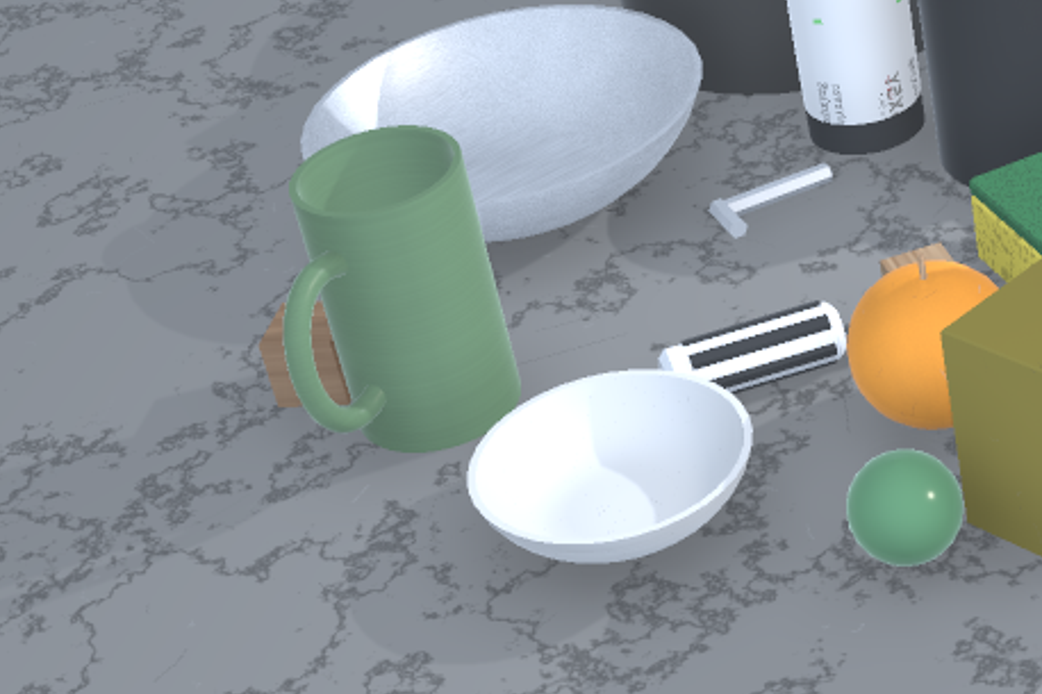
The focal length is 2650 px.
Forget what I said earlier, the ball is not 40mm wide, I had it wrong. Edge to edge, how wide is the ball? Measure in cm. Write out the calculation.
Depth: about 88.7 cm
Opposite edges: (864, 466), (944, 546)
Apparent size = sqrt((944 - 864)^2 + (546 - 466)^2) = 113 px
True size = depth * apparent size / focal length = 88.7 * 113 / 2650 = 3.8 cm
